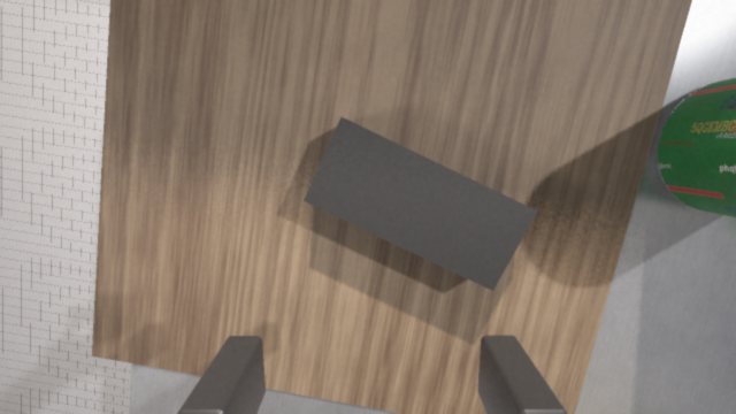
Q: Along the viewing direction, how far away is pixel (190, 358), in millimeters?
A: 256 mm
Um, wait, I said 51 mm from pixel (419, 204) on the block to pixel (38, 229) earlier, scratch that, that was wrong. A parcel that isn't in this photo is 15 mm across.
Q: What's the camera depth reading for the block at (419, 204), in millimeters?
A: 202 mm
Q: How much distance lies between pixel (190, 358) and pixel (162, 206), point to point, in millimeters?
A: 103 mm
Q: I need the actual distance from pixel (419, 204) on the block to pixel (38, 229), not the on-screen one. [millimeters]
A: 1479 mm
